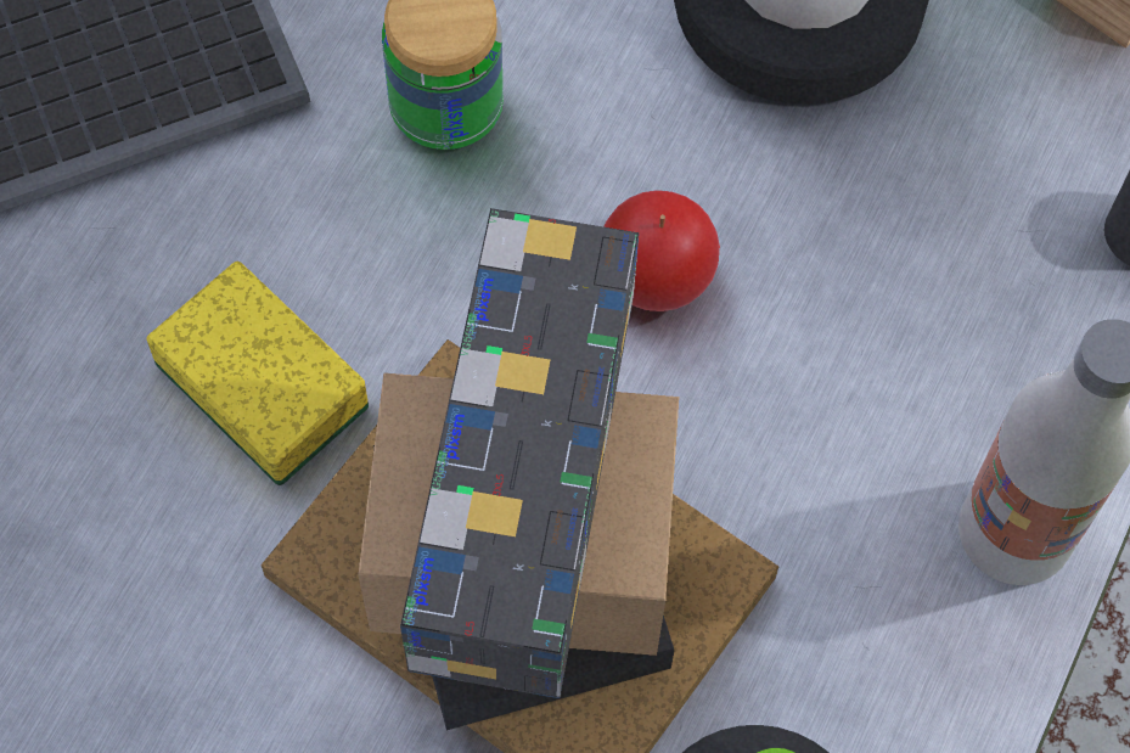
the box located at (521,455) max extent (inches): 8.1
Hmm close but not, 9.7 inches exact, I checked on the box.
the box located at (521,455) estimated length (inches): 9.7
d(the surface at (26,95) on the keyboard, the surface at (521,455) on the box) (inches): 20.8
